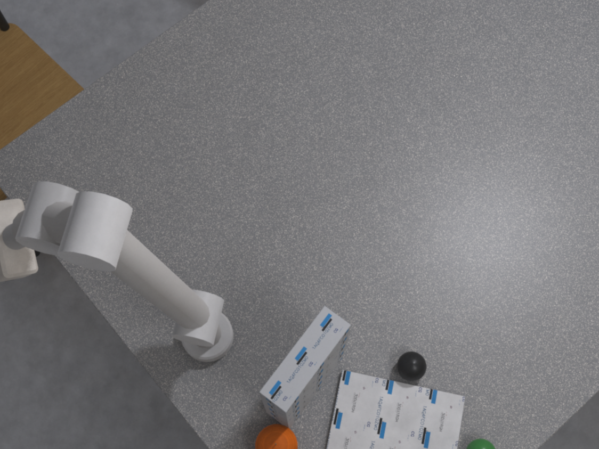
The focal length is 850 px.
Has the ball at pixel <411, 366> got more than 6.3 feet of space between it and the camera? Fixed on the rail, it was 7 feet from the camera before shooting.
yes
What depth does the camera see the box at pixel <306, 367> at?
That's 6 feet.
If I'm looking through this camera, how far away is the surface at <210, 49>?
That's 8.2 feet.
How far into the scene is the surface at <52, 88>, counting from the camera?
Depth: 10.5 feet.
